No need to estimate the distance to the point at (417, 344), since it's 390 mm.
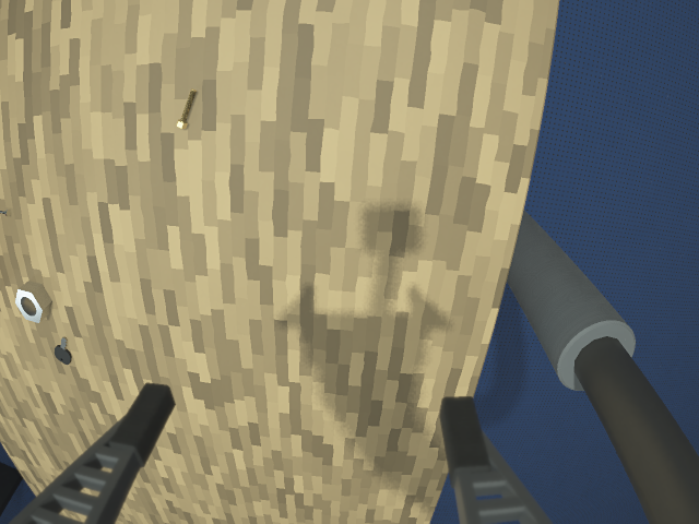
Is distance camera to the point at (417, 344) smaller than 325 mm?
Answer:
no
